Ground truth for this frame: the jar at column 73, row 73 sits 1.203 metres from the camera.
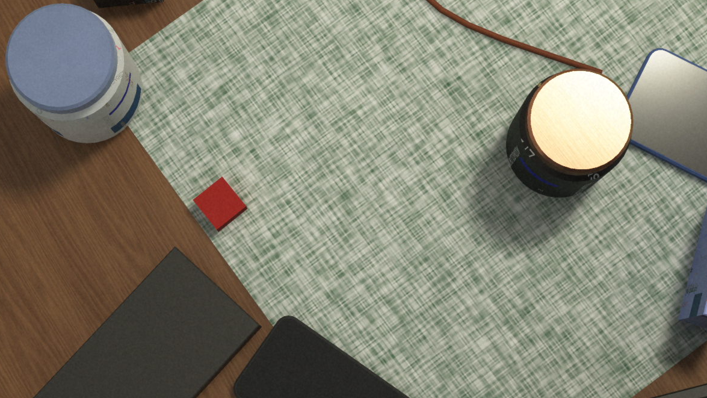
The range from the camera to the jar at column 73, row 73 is 1.203 metres.
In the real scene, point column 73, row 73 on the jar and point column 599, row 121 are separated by 0.462 metres, point to point.
